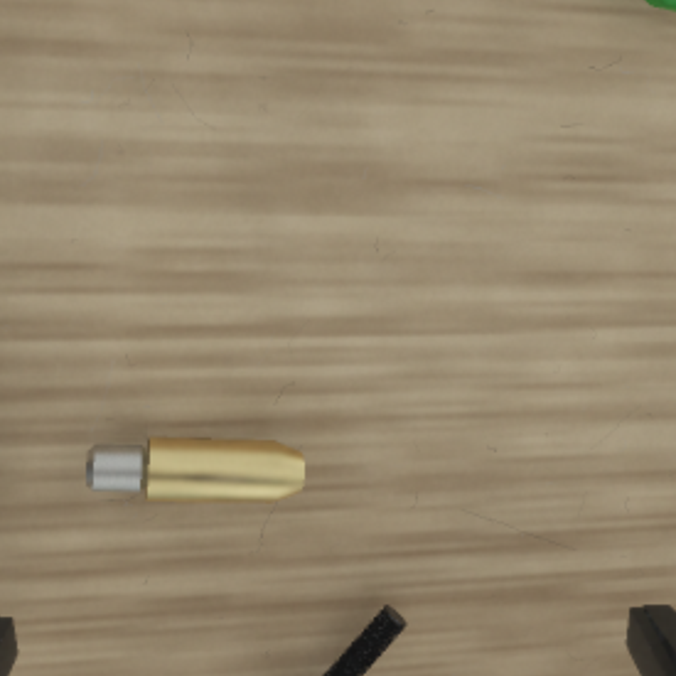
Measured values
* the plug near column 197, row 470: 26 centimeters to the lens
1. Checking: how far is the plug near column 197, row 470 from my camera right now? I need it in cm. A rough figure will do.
26 centimeters.
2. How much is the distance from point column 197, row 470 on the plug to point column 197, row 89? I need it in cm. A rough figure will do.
11 centimeters.
